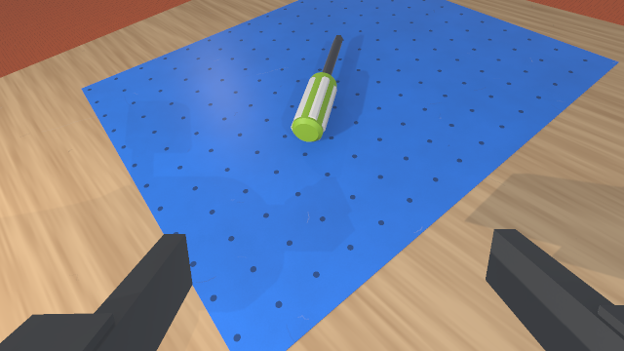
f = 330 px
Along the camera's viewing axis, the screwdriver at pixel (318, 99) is 267 mm out.
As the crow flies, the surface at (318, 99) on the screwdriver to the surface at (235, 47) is 172 mm.
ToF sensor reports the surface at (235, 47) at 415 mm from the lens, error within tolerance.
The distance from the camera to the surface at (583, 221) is 232 mm.
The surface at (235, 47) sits 415 mm from the camera.
